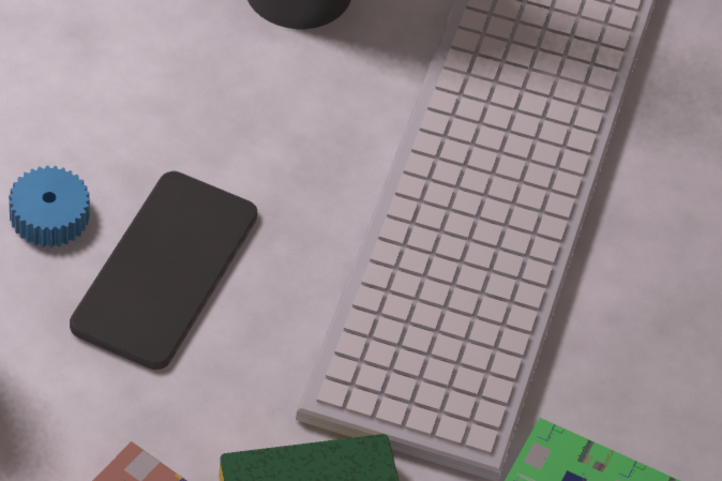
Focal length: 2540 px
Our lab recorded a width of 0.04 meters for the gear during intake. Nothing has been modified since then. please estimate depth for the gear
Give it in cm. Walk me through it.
Physical span = 4.0 cm (as stated)
Edge pixels: (10, 206), (89, 206)
Span in the image = 89 - 10 = 79 px
Depth = focal length × physical span / span in the image = 2540 × 4.0 / 79 = 128.6 cm
